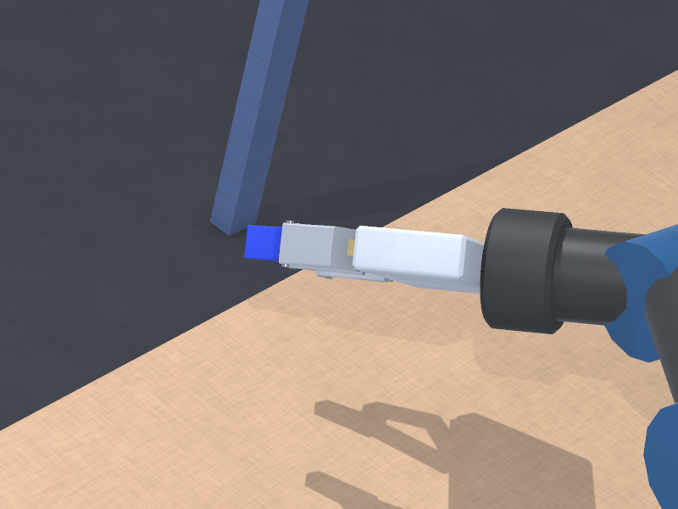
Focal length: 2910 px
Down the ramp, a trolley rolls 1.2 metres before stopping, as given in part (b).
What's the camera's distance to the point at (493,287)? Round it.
1.6 metres

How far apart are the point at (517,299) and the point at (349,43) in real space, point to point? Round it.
2.1 metres

